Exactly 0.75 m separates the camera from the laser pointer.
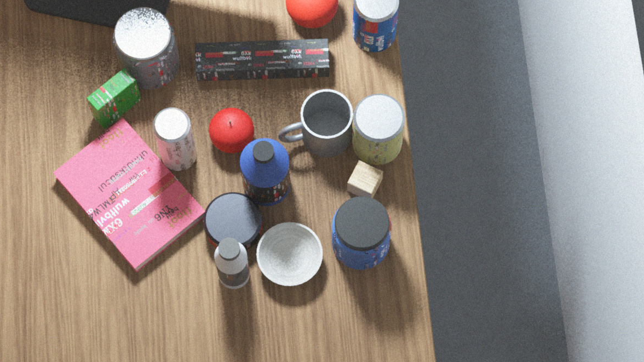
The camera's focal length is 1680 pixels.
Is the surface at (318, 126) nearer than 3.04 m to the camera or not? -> yep
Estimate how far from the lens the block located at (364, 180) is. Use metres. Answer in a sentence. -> The distance between the lens and the block located at (364, 180) is 2.44 m.
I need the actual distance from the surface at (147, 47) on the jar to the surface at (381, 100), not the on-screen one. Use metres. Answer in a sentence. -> A string stretched from the surface at (147, 47) on the jar to the surface at (381, 100) would measure 0.35 m.
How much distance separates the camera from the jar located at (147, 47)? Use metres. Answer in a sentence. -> The camera is separated from the jar located at (147, 47) by 2.42 m.
